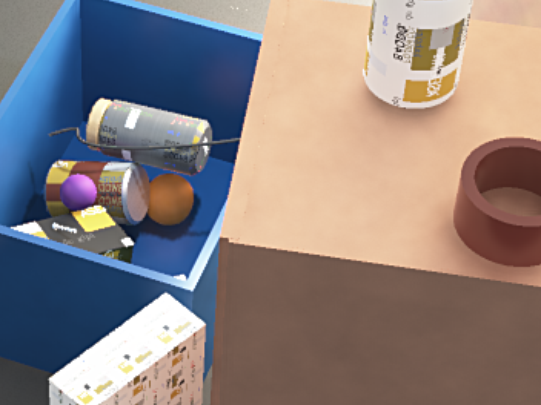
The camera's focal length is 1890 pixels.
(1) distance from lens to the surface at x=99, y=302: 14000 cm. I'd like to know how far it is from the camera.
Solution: I think there's been a mix-up: it looks like 203 cm, not 14000 cm.
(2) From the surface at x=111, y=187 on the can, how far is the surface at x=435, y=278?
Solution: approximately 78 cm
